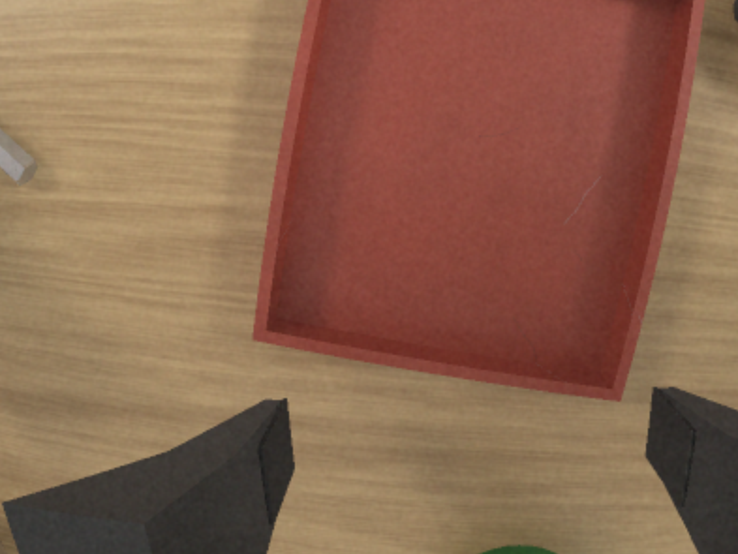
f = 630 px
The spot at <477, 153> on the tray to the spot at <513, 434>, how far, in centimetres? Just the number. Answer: 7.7
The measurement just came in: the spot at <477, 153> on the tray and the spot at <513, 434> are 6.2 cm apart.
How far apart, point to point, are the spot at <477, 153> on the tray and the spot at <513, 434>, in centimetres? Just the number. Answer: 6.2
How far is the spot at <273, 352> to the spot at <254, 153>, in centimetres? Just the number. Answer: 4.2
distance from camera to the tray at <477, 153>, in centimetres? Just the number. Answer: 11.9
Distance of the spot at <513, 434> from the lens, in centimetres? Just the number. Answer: 13.3
